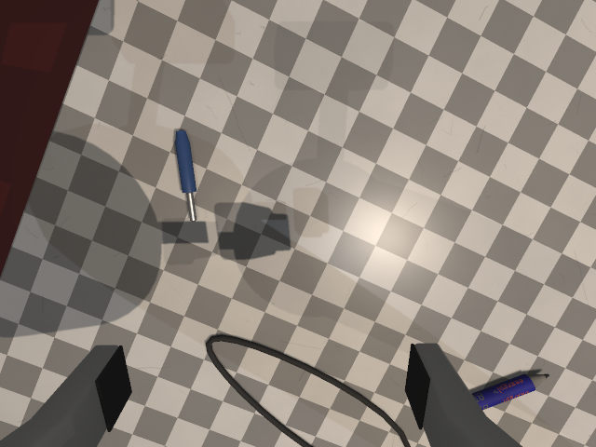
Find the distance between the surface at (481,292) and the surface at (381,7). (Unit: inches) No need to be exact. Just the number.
8
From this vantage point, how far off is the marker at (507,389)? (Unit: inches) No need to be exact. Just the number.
10
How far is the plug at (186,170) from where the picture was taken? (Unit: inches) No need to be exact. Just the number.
8
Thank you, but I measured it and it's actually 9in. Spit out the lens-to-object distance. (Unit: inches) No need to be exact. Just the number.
9
